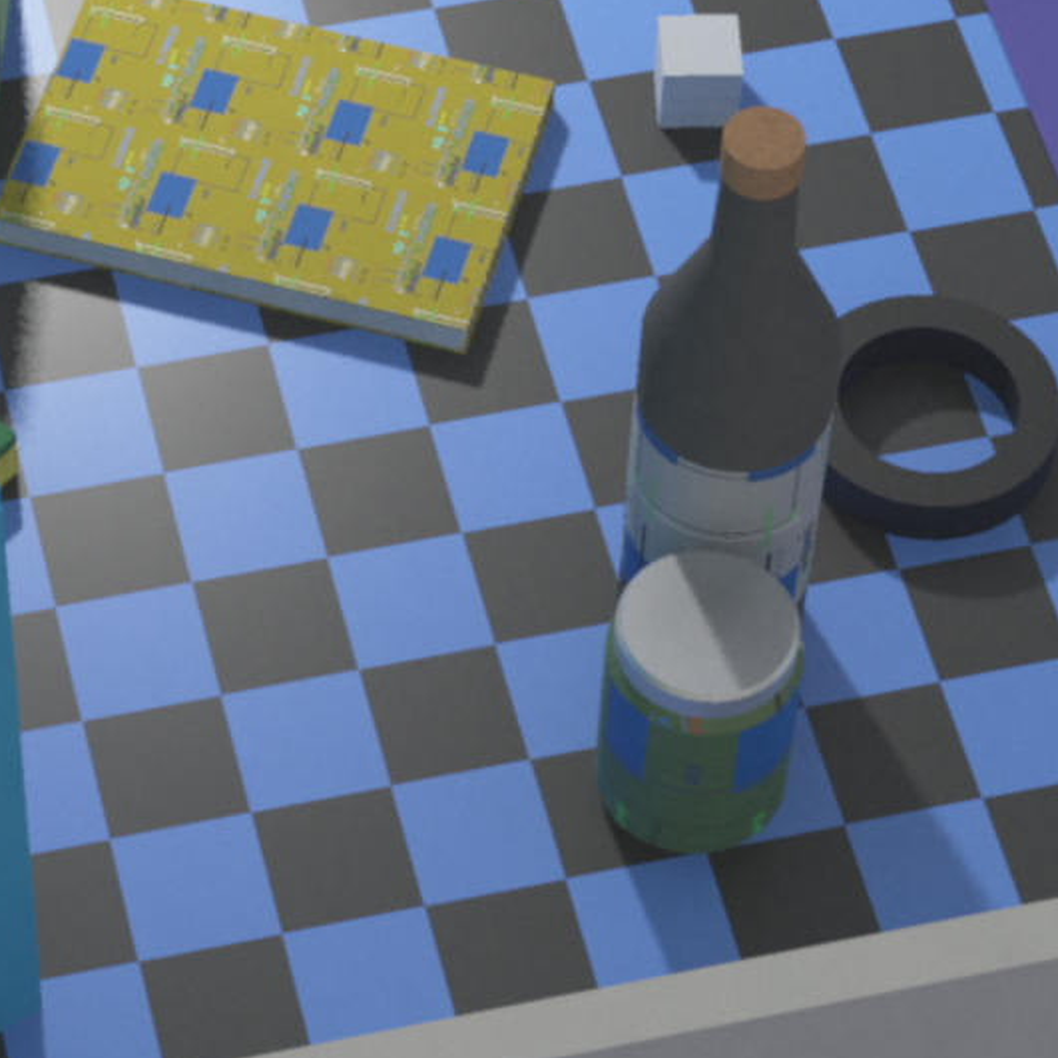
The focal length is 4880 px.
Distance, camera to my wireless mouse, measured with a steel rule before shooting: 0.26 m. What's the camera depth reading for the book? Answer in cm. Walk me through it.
Actual size ≈ 21.5 cm
Edges: (37, 105), (512, 219)
Apparent size = √((512 - 37)² + (219 - 105)²) = 488 px
Distance from the camera = focal length × actual size / apparent size = 4880 × 21.5 / 488 = 215.0 cm
